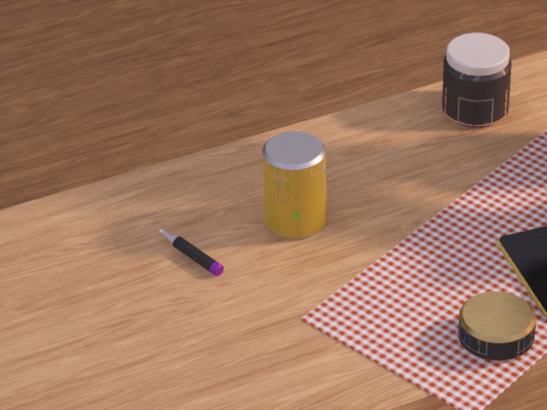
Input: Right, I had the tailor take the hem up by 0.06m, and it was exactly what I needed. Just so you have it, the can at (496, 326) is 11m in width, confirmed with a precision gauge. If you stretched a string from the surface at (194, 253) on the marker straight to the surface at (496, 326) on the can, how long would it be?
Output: 0.37m
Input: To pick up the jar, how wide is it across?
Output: 0.08m
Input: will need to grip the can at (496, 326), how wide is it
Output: About 0.08m, going by the photo. Is 11m a typo?
